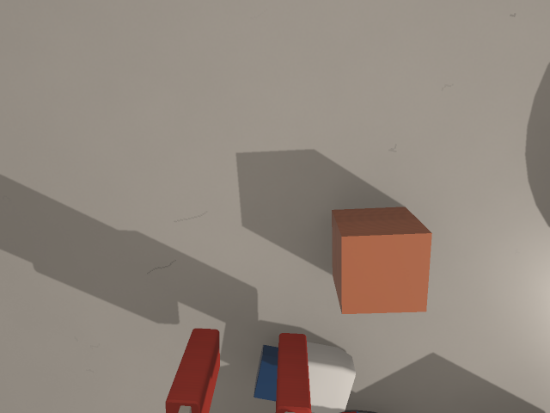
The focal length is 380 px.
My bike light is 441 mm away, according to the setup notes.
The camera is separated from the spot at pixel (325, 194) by 138 mm.
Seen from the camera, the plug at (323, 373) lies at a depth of 144 mm.
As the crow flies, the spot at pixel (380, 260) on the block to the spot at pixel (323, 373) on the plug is 57 mm.
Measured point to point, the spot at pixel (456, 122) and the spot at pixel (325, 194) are 51 mm apart.
